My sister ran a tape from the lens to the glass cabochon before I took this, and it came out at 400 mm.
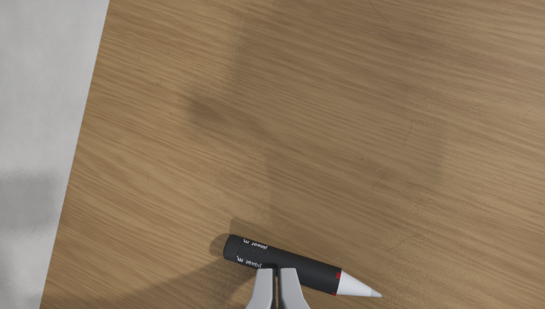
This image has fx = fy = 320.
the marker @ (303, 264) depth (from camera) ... 166 mm
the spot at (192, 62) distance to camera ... 183 mm
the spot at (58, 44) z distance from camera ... 206 mm
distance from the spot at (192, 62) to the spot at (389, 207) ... 134 mm
